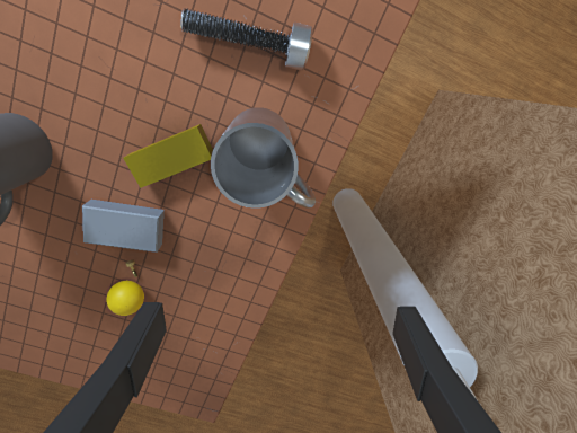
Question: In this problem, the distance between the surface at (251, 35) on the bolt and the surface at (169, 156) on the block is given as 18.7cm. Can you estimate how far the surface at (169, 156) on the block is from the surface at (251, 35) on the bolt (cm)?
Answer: It comes to 18.7cm.

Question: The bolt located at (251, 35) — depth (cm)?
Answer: Depth: 43.7cm.

